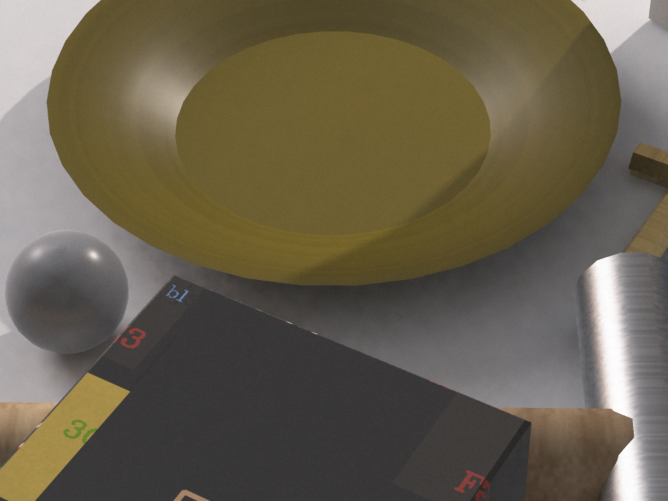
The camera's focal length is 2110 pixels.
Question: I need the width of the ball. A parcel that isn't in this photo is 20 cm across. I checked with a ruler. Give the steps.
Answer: Depth ≈ 51.1 cm
Endpoints: (5, 291), (128, 291)
Size in the image = 128 − 5 = 123 px
Real size = depth × size in the image / focal length = 51.1 × 123 / 2110 = 3.0 cm
